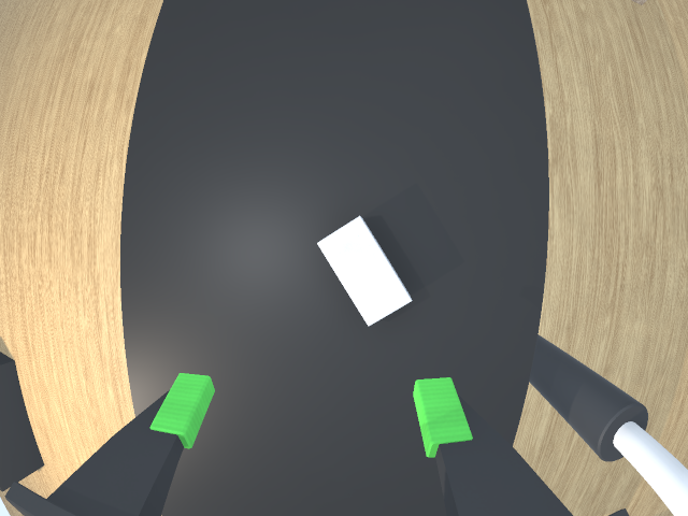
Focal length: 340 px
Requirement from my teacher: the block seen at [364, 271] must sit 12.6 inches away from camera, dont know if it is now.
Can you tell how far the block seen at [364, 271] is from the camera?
11.8 inches
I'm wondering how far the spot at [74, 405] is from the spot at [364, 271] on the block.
80.2 inches
